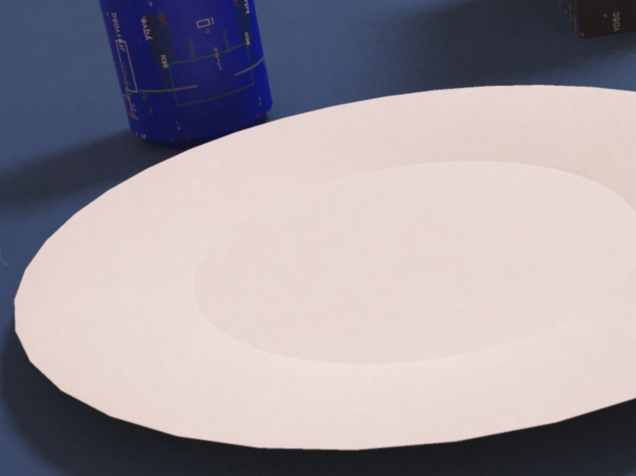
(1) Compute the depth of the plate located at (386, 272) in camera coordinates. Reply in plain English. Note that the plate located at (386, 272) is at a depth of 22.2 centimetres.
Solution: Depth: 22.2 centimetres.
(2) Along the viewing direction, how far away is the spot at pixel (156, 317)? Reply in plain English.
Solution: The camera is 21.2 centimetres from the spot at pixel (156, 317).
